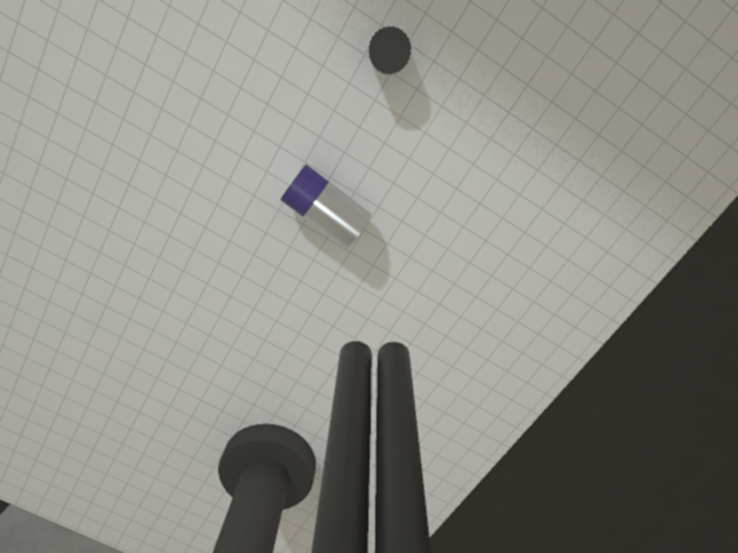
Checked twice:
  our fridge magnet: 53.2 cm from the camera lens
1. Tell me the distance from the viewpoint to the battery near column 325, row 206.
34.8 cm
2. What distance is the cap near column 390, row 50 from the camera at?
31.6 cm
